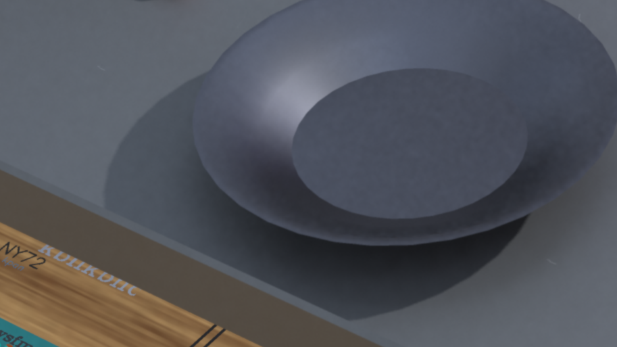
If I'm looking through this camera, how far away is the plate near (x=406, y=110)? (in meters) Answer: 1.036 m
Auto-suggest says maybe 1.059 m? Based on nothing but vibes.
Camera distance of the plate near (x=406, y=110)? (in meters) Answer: 1.036 m
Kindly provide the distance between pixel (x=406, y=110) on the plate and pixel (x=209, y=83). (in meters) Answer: 0.066 m
